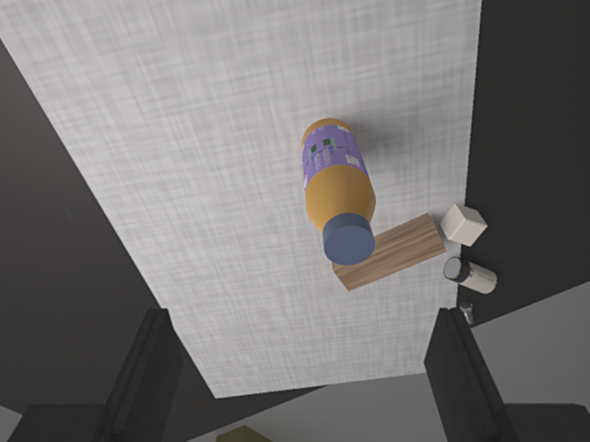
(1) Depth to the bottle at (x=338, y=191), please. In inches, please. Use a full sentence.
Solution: Along the camera's viewing axis, the bottle at (x=338, y=191) is 9.3 inches out.
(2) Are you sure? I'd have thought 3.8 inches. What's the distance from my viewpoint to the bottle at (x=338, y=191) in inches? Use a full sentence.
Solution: The depth of the bottle at (x=338, y=191) is 9.3 inches.
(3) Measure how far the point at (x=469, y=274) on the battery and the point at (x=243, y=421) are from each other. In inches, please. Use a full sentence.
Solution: Going straight from the point at (x=469, y=274) on the battery to the point at (x=243, y=421) covers 86.5 inches.
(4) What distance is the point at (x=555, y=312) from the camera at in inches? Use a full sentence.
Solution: The distance from the camera to the point at (x=555, y=312) is 67 inches.
